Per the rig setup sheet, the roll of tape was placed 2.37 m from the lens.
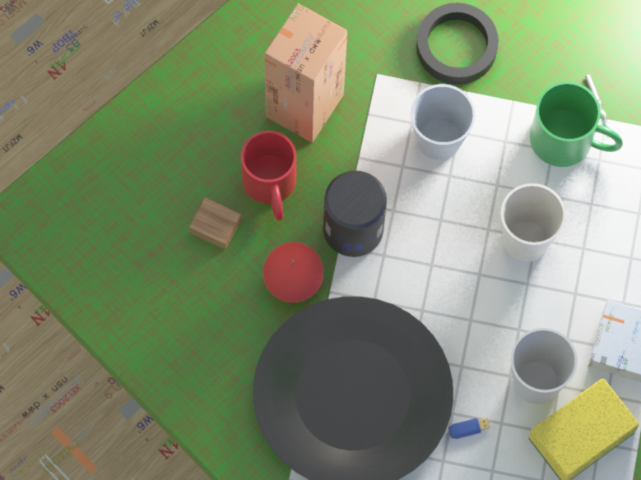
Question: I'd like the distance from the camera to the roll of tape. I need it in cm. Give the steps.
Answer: Depth = 237.0 cm (from the question)
So the depth is 237.0 cm.
